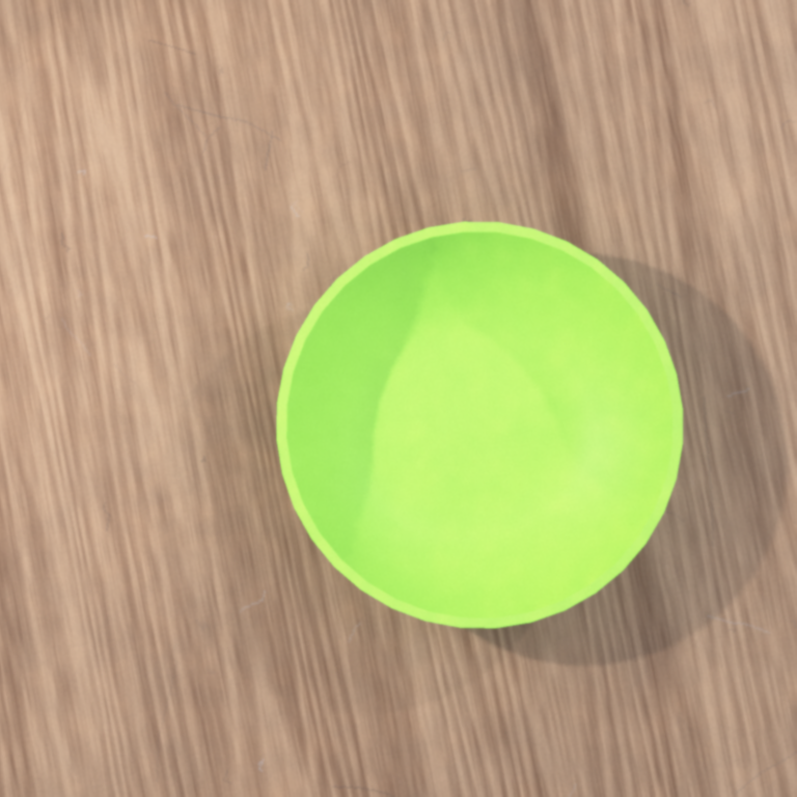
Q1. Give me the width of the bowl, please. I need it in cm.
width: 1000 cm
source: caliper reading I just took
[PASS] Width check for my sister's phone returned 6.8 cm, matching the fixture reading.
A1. I think there's been a mix-up: it looks like 12.6 cm, not 1000 cm.

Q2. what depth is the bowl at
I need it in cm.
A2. 47.3 cm

